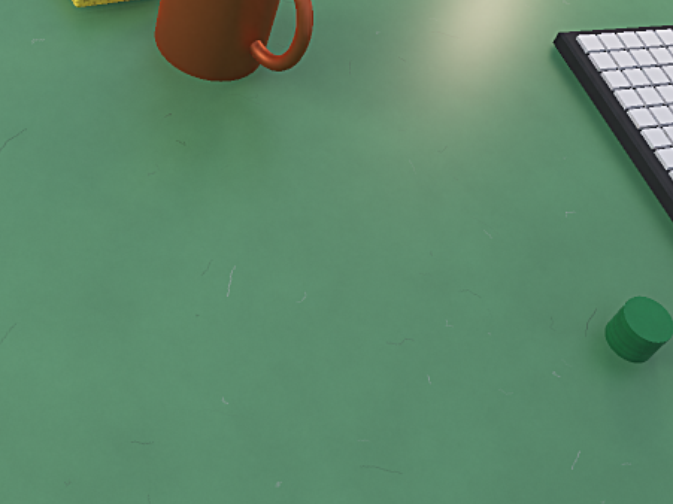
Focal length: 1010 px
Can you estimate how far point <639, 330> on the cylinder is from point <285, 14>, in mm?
~320 millimetres.

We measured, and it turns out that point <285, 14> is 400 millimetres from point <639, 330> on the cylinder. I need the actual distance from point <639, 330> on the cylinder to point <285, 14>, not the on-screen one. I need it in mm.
400 millimetres.

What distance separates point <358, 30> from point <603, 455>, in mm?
~422 millimetres.

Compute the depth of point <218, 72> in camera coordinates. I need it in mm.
~798 millimetres.

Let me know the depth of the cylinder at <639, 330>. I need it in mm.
~732 millimetres.

